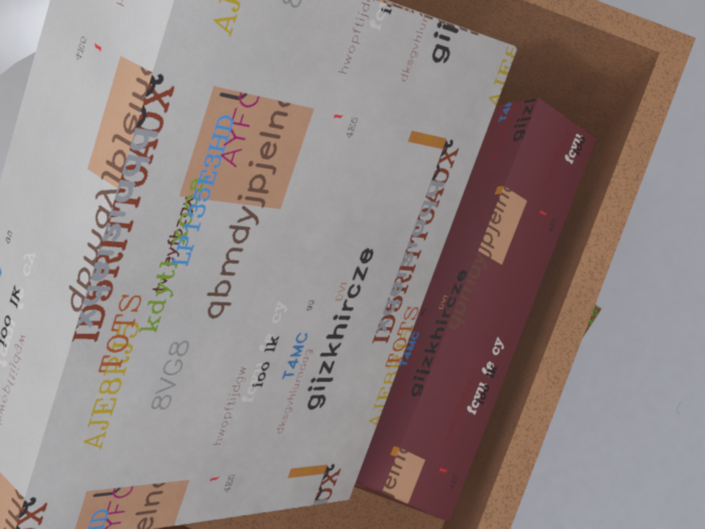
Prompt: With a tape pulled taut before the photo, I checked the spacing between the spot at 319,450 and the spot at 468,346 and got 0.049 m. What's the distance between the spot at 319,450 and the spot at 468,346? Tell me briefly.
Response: The stated value is 0.049 m.

